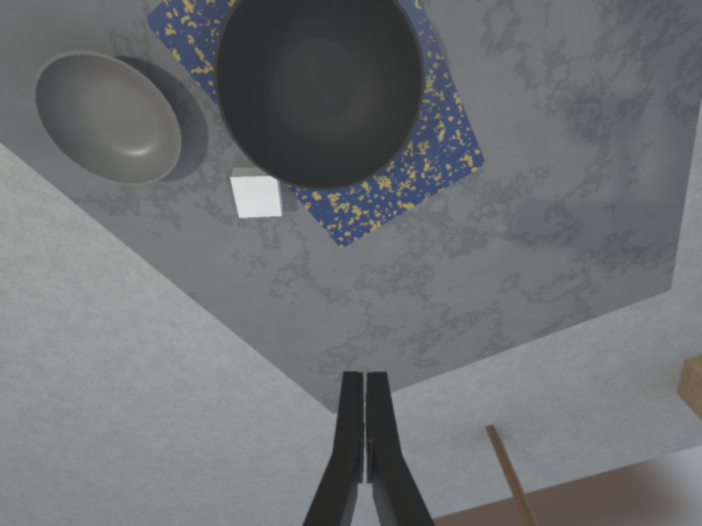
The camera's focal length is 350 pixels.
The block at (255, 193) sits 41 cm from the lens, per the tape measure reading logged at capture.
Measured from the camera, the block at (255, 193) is 41 cm away.
